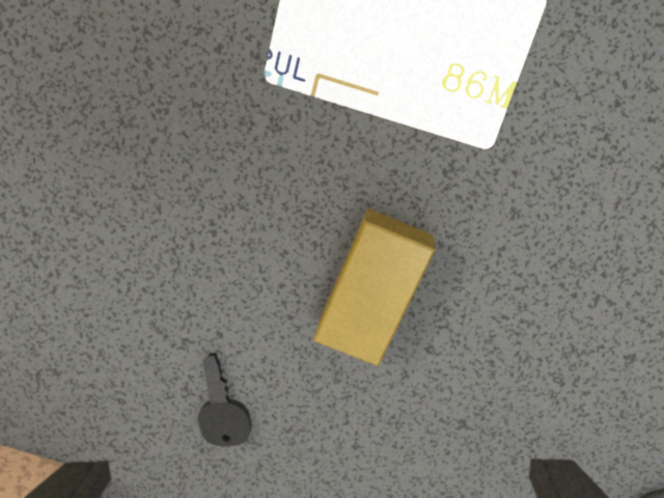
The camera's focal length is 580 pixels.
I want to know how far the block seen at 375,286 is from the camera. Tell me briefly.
Close to 21.2 cm.
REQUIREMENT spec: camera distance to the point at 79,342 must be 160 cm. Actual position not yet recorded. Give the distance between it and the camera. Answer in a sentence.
It's roughly 25.7 cm from the lens.
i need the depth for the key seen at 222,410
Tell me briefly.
Maybe 25.7 cm.
